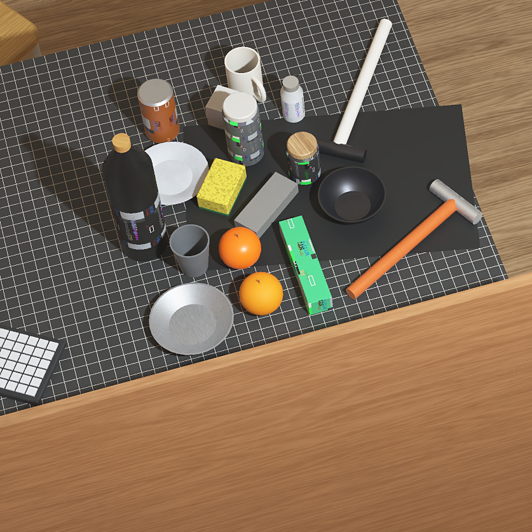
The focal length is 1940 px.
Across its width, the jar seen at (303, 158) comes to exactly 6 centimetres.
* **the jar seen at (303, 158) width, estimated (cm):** 6
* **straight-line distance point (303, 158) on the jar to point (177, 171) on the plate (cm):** 26
